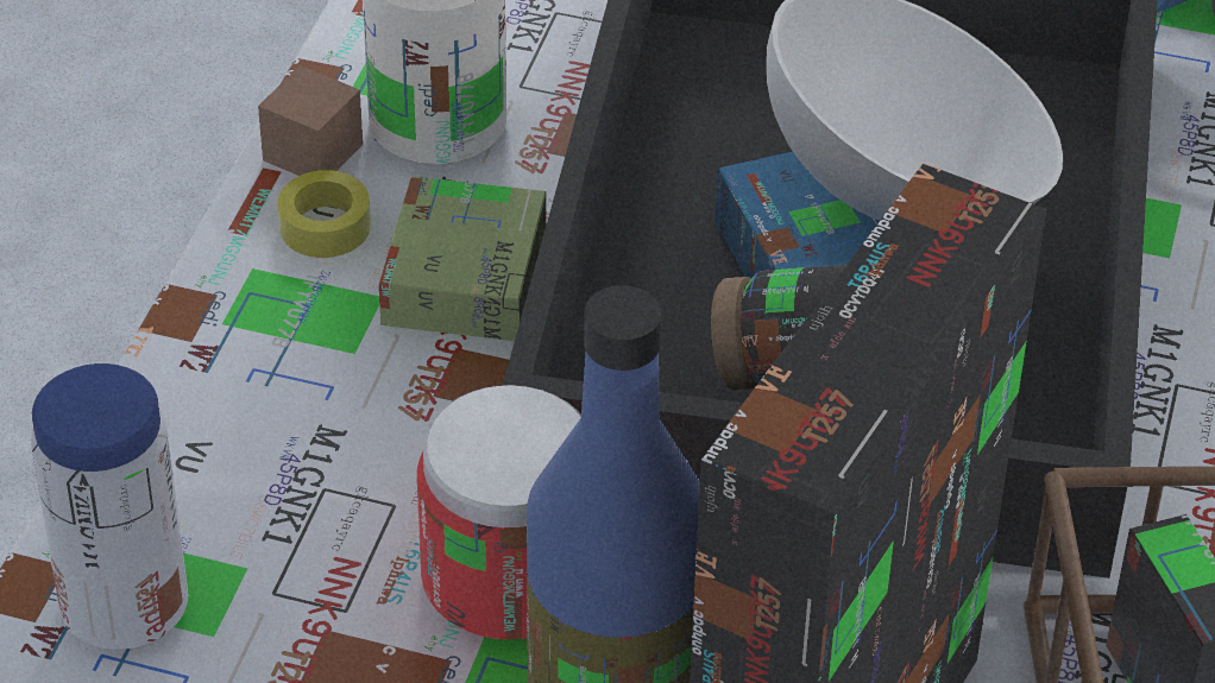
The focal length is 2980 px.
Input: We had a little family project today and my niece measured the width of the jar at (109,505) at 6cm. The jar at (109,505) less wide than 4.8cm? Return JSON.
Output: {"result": false}
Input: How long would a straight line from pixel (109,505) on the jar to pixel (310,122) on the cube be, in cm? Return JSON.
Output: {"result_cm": 35.1}
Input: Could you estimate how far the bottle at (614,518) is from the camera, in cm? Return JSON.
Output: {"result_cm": 119.2}
